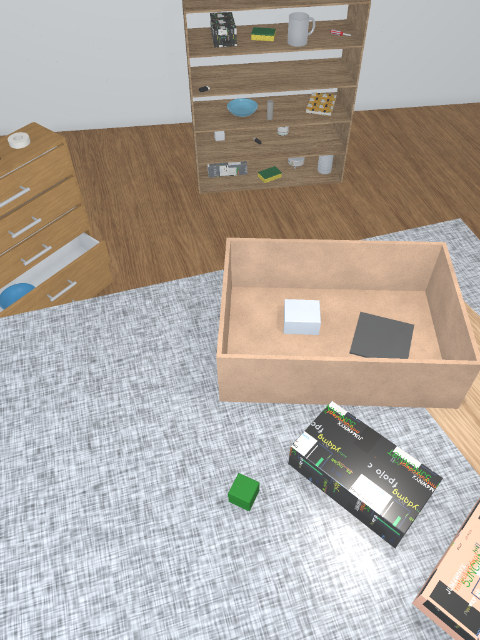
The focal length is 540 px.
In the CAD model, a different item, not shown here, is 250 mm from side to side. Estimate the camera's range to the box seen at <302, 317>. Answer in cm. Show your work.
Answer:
Real size ≈ 6.3 cm
Opposite edges: (284, 317), (320, 317)
Size in pixels = 320 - 284 = 36 px
Distance = focal length × real size / size in pixels = 540 × 6.3 / 36 = 94.5 cm
